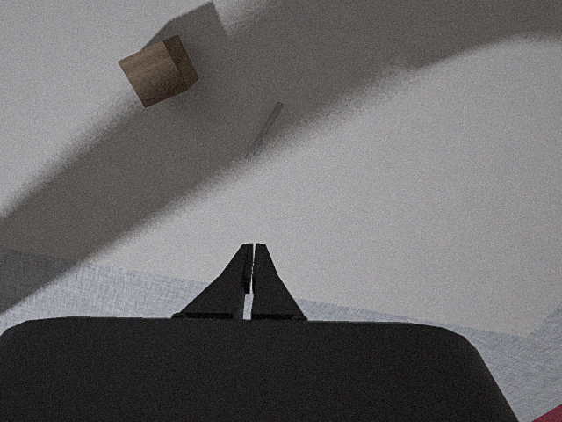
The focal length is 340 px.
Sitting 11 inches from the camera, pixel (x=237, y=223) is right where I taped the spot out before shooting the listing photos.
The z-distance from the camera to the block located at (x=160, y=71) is 7 inches.
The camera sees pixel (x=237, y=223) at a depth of 11 inches.
